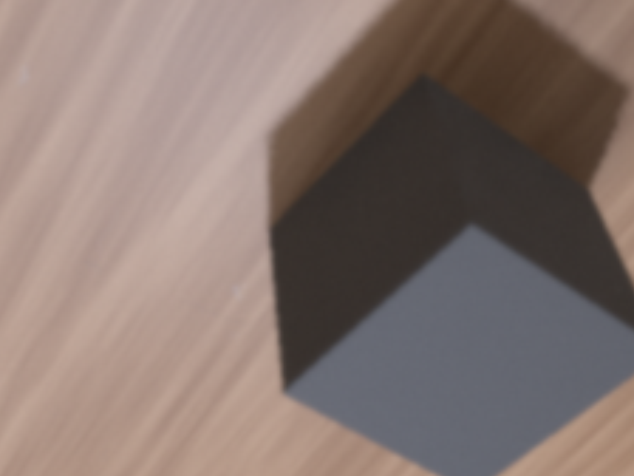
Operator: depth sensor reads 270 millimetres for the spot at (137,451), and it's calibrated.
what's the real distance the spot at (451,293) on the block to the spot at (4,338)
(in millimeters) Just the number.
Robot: 109
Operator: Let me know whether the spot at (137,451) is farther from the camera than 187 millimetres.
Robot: yes
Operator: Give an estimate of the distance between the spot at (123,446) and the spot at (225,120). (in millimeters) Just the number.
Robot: 95
